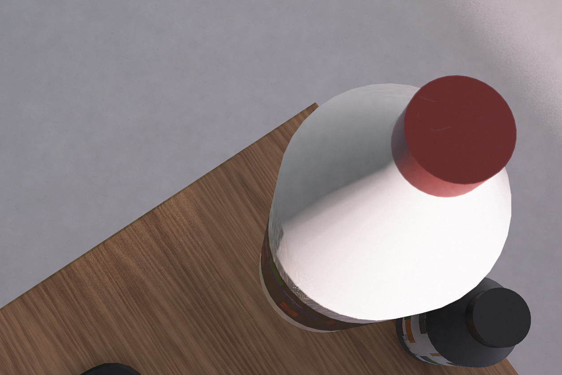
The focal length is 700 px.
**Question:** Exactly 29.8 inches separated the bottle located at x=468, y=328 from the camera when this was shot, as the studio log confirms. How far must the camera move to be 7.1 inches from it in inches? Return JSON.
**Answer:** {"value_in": 22.7}

